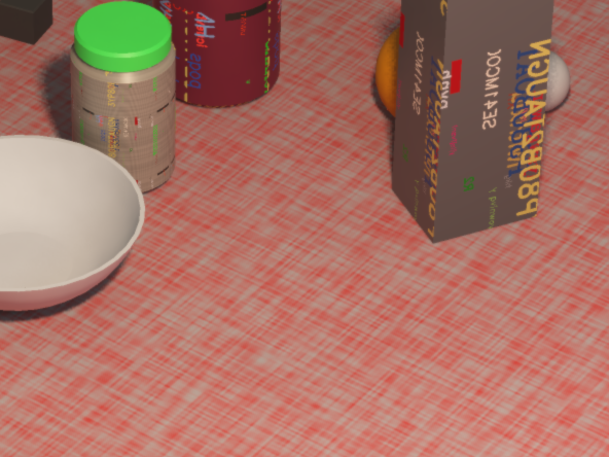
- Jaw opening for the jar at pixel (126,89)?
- about 0.07 m
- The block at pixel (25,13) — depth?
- about 2.36 m
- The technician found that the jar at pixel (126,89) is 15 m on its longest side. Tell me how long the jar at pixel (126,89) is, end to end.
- Roughly 0.11 m. The 15 m figure must have the wrong number or unit.
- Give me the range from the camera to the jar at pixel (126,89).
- about 2.18 m
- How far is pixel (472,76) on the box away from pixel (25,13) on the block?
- about 0.37 m
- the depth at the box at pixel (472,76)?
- about 2.13 m
